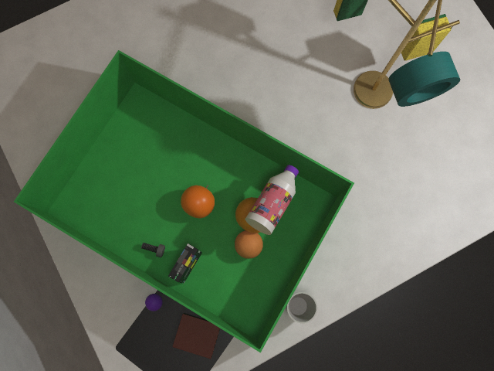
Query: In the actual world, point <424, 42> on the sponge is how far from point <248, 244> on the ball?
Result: 0.578 metres.
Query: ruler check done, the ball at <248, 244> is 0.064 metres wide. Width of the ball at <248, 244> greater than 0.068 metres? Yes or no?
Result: No.
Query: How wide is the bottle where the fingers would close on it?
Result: 0.061 metres.
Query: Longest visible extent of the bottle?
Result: 0.159 metres.
